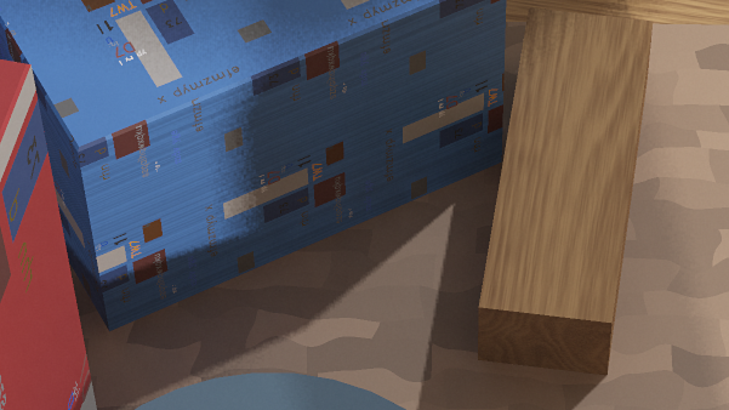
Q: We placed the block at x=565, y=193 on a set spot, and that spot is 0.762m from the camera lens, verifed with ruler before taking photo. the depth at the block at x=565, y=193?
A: 0.762m.
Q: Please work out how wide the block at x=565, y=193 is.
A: 0.036m.
